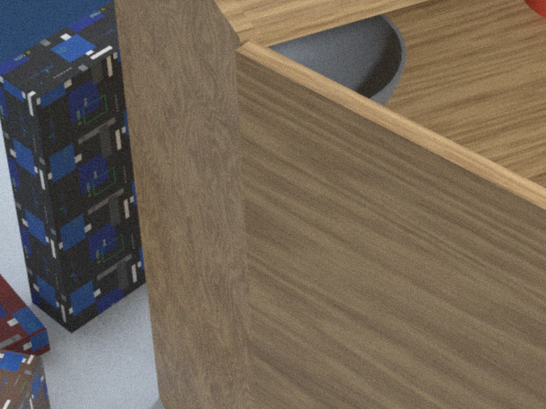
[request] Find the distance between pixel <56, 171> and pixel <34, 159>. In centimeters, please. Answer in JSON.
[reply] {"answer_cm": 2.1}
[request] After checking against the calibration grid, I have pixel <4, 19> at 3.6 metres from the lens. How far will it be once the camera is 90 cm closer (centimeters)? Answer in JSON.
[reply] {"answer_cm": 270}
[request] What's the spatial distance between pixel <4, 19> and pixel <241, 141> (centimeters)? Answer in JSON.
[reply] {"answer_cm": 254.1}
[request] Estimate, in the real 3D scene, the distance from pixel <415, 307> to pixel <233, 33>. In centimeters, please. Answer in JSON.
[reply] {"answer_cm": 19.6}
